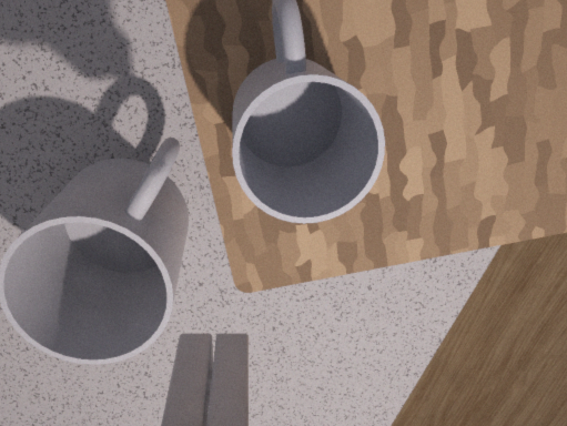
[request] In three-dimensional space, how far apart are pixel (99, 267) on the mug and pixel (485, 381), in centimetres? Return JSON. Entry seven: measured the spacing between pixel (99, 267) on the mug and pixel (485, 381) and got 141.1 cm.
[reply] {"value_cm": 141.1}
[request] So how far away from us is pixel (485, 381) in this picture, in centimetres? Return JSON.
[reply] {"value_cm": 150.3}
